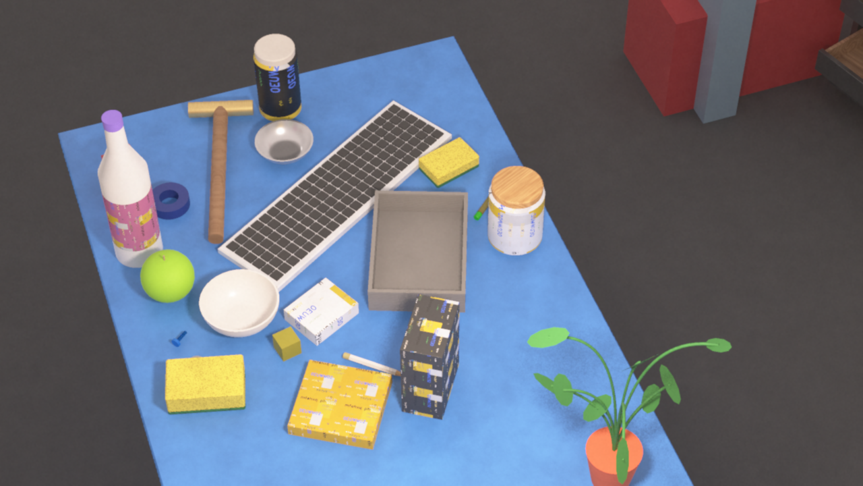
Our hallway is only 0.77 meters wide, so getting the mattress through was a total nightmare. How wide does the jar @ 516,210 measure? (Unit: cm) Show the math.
Depth ~ 268.7 cm
Endpoints: (488, 209), (543, 211)
Size in pixels = sqrt((543 - 488)**2 + (211 - 209)**2) = 55 px
Focal length ~ 1720 px
Physical size = depth * size in pixels / focal length = 268.7 * 55 / 1720 = 8.6 cm
